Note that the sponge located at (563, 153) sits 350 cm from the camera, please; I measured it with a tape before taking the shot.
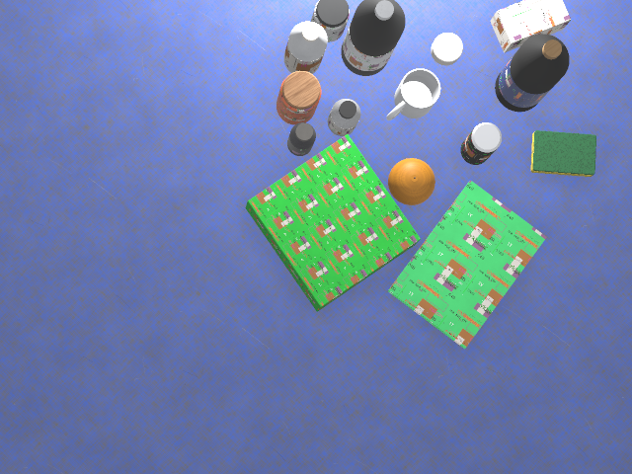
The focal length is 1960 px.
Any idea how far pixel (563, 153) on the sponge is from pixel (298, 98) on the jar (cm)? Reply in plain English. Straight-line distance, pixel (563, 153) on the sponge to pixel (298, 98) on the jar: 50 centimeters.
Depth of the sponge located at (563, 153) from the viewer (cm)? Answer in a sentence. The depth of the sponge located at (563, 153) is 350 centimeters.
